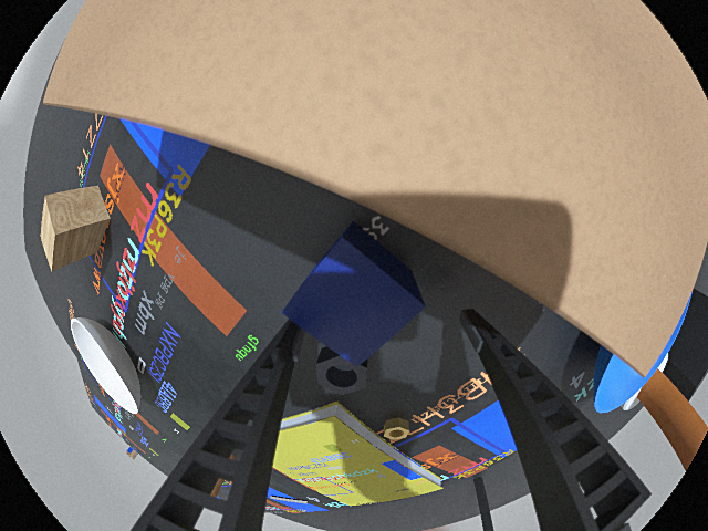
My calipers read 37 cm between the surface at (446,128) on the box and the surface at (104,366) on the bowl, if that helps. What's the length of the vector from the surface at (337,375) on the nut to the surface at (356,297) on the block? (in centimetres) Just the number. 7.2
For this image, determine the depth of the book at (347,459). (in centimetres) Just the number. 14.7
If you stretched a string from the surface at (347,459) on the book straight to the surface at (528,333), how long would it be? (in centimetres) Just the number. 15.8
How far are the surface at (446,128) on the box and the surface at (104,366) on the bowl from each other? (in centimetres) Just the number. 37
